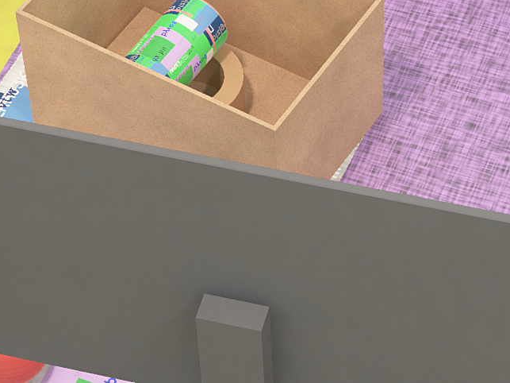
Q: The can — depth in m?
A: 2.25
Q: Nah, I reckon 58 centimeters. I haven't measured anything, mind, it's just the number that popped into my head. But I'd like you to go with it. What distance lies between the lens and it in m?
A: 2.25
